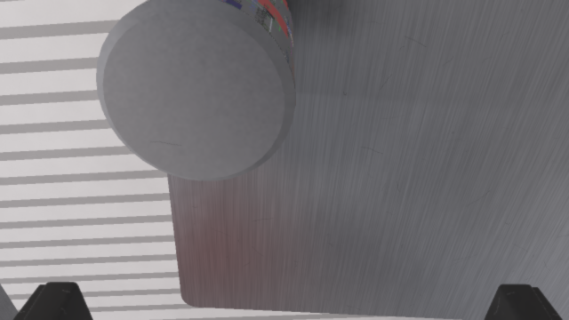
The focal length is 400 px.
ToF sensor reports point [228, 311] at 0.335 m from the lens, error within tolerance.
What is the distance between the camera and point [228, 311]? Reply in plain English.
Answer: 0.335 m.
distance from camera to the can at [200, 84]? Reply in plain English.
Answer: That's 0.125 m.
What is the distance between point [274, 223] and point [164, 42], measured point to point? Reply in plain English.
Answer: Straight line: 0.184 m.
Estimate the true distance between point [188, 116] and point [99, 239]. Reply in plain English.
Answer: Straight line: 0.207 m.
